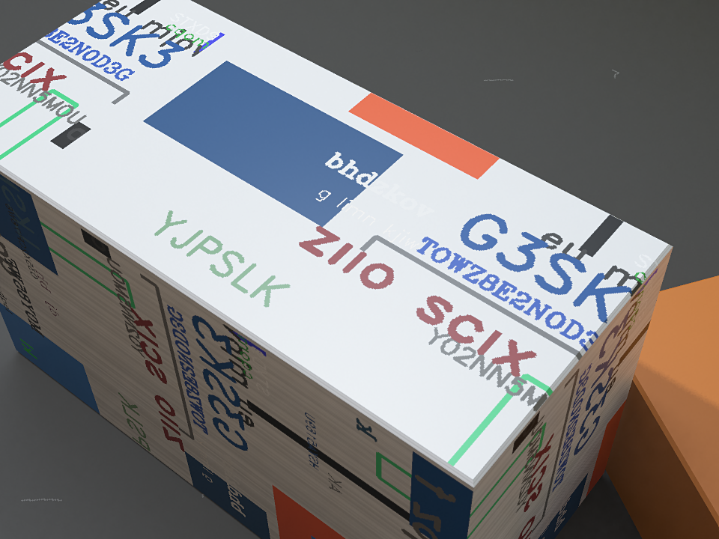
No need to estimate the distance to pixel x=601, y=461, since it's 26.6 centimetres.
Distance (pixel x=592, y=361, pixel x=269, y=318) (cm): 6.1
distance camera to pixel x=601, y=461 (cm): 26.6
